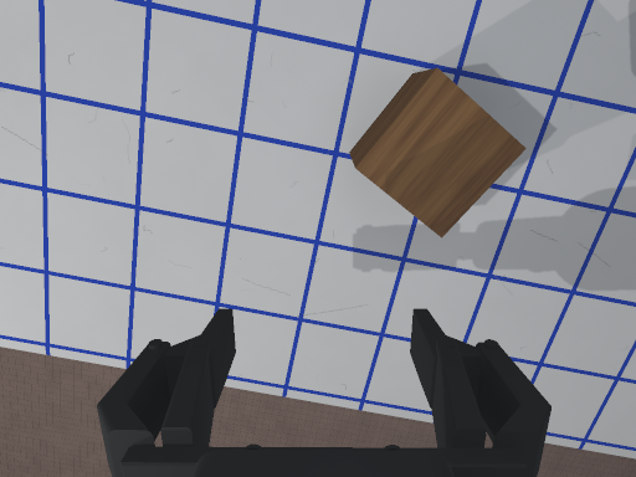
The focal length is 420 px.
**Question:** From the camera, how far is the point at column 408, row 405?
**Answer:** Looks like 300 mm.

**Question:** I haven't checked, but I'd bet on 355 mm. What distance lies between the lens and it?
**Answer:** I'd say 300 mm.

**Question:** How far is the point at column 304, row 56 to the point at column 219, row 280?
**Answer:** Around 145 mm, point to point.

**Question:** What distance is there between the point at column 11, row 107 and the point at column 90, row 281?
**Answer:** Roughly 111 mm in a straight line.

